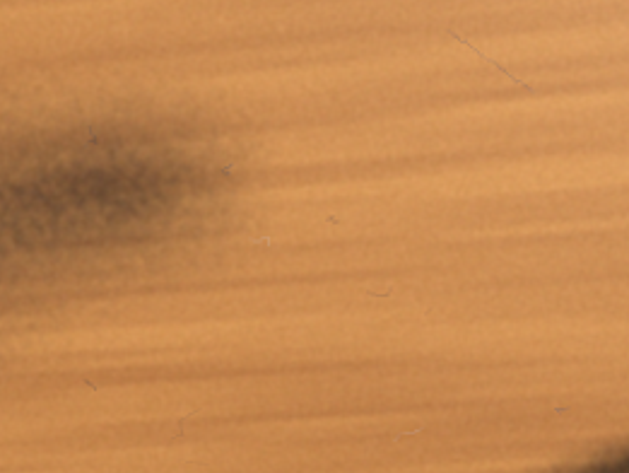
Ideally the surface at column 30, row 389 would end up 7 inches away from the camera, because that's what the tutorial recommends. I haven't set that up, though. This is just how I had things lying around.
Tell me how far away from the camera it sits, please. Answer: roughly 8 inches
